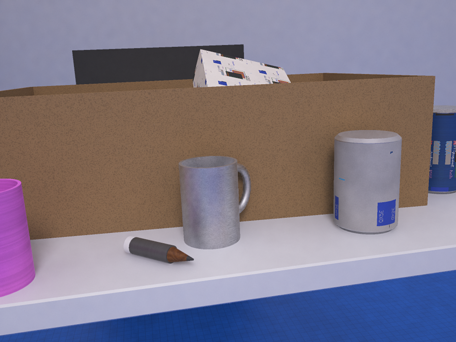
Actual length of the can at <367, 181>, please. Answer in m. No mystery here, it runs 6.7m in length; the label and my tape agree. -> It looks closer to 0.12m, so I'd double-check that 6.7m.
